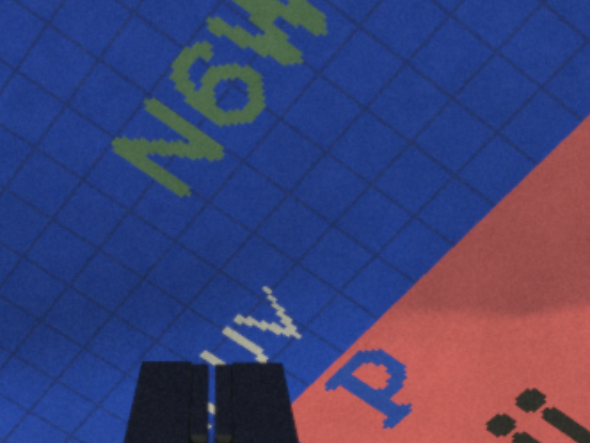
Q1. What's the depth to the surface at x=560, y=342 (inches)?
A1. It's roughly 5.4 inches from the lens.

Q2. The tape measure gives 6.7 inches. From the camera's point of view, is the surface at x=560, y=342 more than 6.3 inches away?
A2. yep

